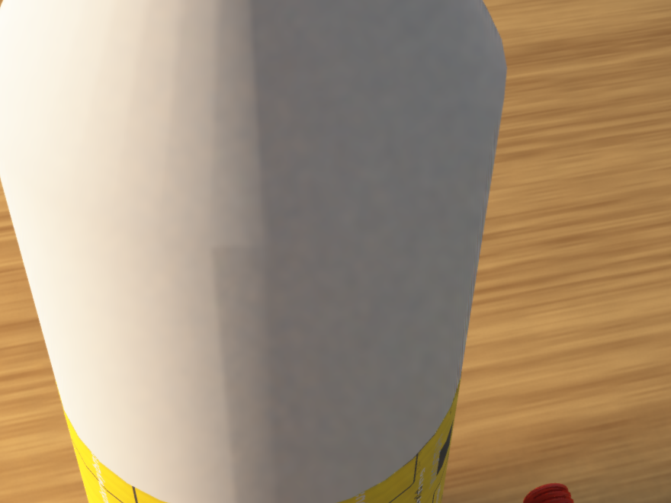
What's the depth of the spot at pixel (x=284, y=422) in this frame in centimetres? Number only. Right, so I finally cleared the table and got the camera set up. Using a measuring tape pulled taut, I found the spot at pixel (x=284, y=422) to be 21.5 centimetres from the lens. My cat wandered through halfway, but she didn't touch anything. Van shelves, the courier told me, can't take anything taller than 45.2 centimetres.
21.5
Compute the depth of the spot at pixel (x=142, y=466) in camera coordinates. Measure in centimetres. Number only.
23.5
